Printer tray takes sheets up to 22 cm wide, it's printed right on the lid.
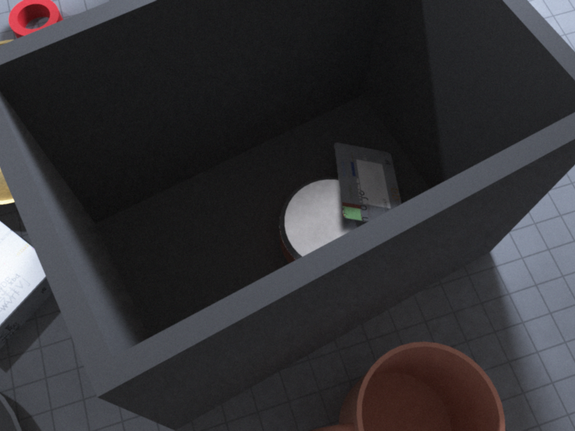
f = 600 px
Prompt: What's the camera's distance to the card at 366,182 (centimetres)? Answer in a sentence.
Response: The card at 366,182 sits about 50.7cm away.

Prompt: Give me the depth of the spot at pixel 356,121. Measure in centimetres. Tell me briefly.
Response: Depth: 56.8cm.

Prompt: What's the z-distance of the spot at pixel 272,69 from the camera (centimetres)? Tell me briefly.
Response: Approximately 46.4cm.

